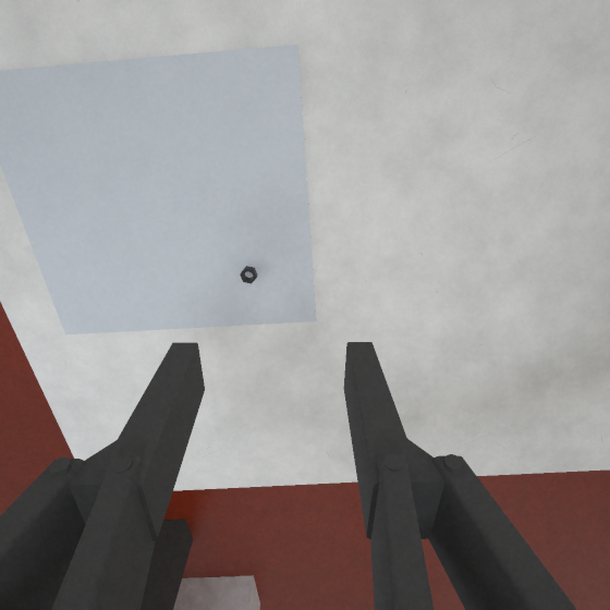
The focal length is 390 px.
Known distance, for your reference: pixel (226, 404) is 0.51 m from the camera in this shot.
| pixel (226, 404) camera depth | 0.51 m |
